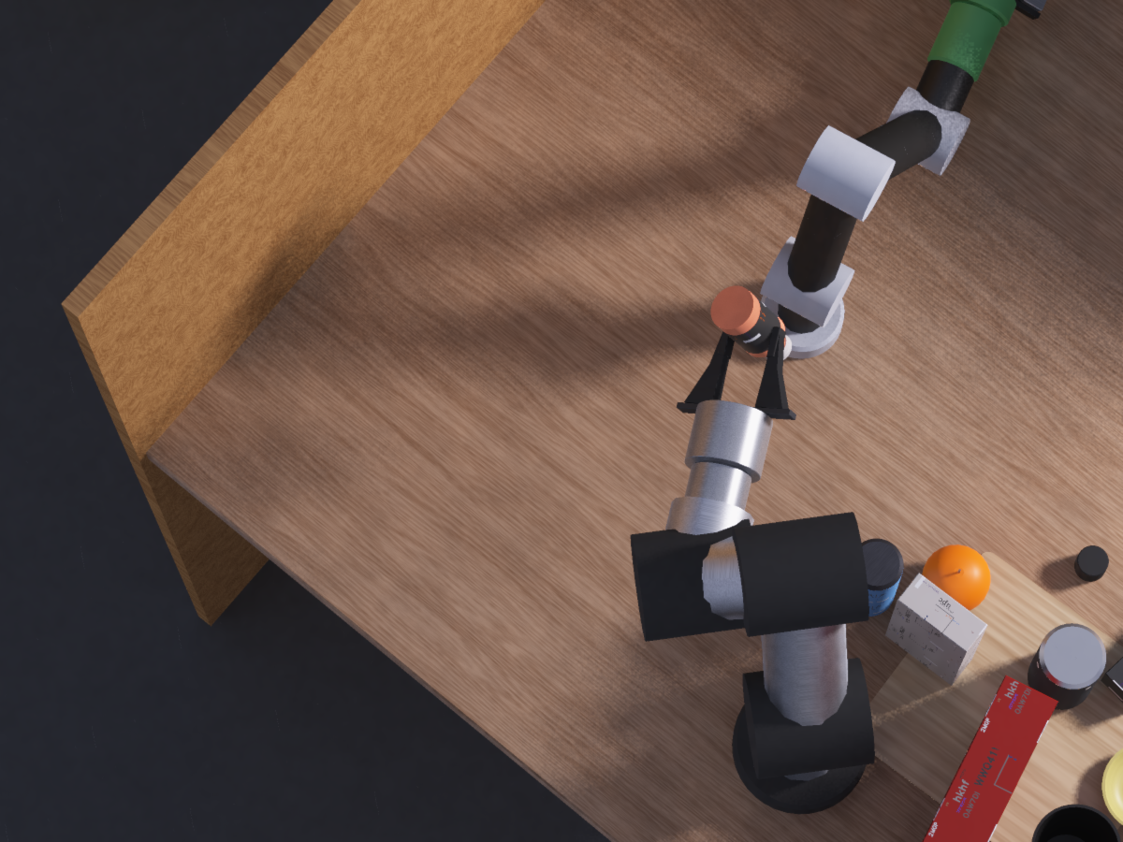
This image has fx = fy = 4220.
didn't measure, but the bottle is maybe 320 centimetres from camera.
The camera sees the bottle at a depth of 404 centimetres.
